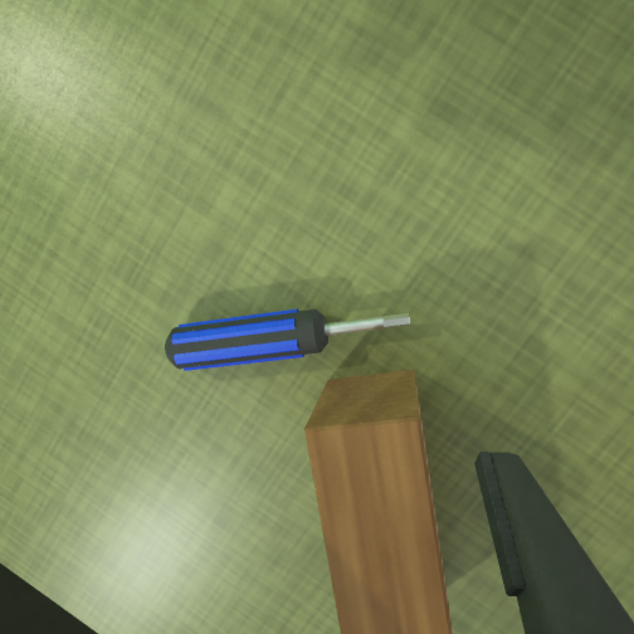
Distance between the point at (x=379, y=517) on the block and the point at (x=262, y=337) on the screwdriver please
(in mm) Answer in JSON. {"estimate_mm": 75}
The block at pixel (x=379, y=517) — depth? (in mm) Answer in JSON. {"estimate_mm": 151}
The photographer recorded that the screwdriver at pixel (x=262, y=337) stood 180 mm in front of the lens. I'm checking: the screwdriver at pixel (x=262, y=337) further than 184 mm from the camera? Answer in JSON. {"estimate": false}
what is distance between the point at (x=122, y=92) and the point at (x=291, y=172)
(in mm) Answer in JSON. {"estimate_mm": 74}
